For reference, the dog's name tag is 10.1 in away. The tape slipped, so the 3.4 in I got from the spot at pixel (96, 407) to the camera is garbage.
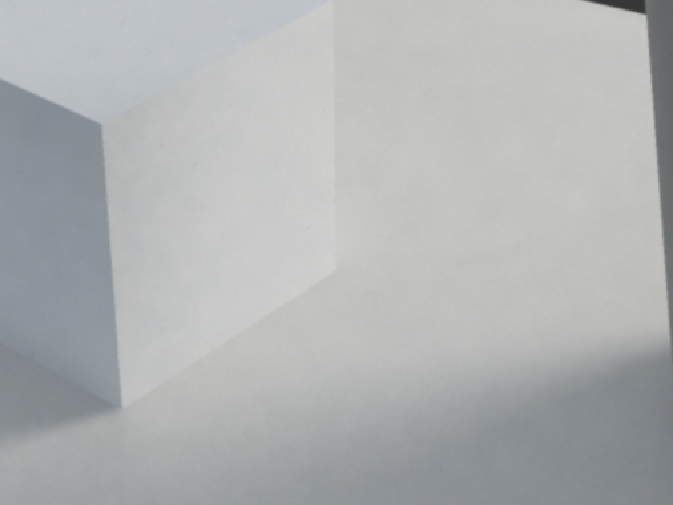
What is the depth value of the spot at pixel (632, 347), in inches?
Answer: Around 15.9 in.
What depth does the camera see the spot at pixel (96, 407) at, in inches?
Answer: I'd say 15.4 in.
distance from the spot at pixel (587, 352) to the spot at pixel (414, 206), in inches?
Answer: roughly 2.2 in
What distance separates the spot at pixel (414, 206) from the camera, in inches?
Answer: The depth is 17.4 in.
